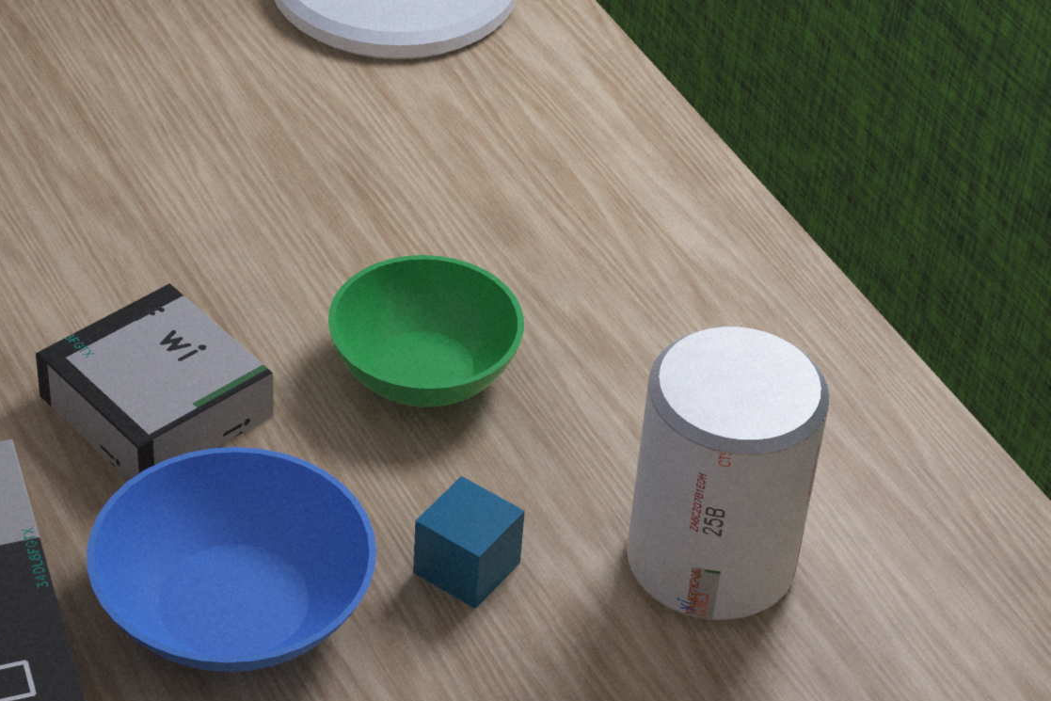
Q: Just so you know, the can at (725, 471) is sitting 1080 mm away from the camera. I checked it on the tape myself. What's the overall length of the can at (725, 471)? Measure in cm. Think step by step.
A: Distance ~ 108.0 cm (your figure)
Endpoints: (709, 619), (747, 328)
Size in pixels = sqrt((747 - 709)**2 + (619 - 328)**2) = 293 px
Focal length ~ 2570 px
Real size = distance * size in pixels / focal length = 108.0 * 293 / 2570 = 12.3 cm
